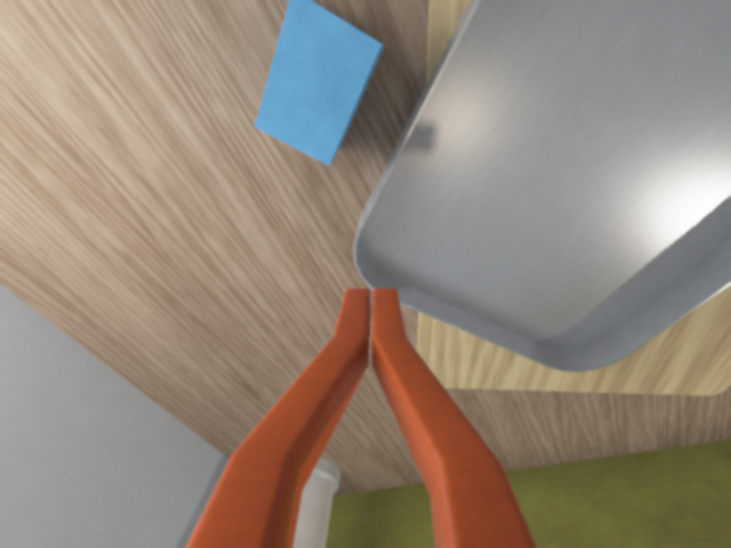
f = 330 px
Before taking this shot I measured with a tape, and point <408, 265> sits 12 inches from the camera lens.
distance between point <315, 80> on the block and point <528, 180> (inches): 6.7
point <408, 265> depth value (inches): 12
